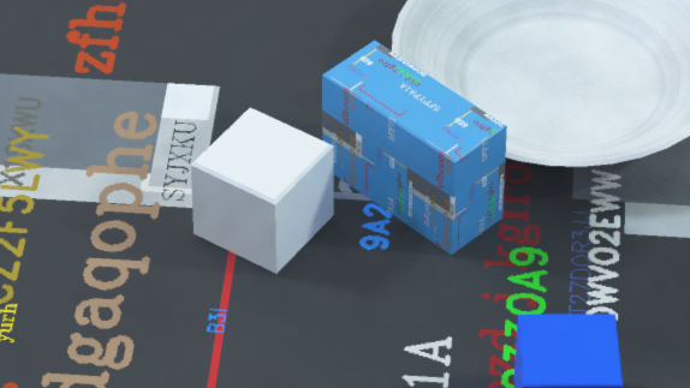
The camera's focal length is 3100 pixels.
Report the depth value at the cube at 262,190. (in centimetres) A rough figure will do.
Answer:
120 centimetres
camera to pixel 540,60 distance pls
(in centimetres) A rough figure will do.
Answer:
131 centimetres
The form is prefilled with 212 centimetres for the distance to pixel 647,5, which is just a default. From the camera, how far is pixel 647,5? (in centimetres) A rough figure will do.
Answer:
133 centimetres
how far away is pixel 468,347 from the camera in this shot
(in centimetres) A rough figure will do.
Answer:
120 centimetres
